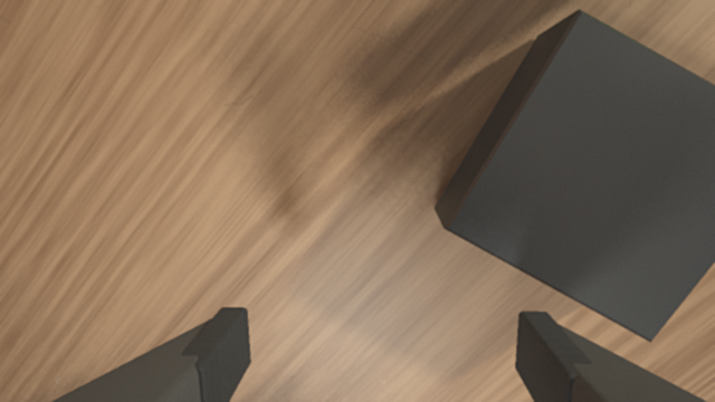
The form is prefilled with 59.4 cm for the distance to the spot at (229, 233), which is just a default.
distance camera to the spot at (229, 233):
13.4 cm.
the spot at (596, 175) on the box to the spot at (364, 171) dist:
6.3 cm.
